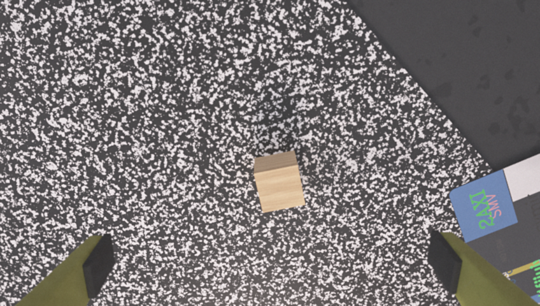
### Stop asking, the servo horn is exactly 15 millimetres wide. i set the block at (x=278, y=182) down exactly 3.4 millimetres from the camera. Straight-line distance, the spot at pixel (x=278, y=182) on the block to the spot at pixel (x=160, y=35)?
About 79 millimetres

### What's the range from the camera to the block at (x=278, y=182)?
Roughly 172 millimetres. The 3.4 millimetres figure must have the wrong number or unit.

